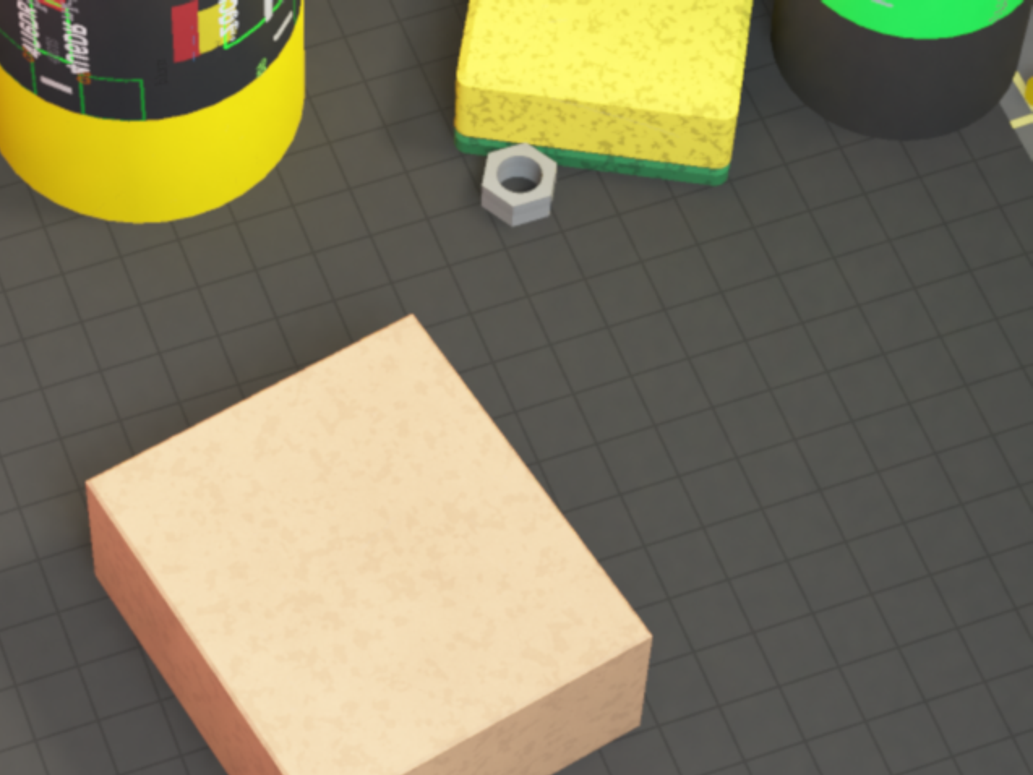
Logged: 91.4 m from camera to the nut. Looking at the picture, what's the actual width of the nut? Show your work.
91.4 m can't be right, so I'll go by the picture.
Distance from the camera ≈ 91.4 cm
Opposite edges: (483, 178), (552, 190)
Size in the image = √((552 − 483)² + (190 − 178)²) = 70 px
Focal length ≈ 3930 px
Physical size = distance from the camera × size in the image ÷ focal length = 91.4 × 70 ÷ 3930 = 1.6 cm
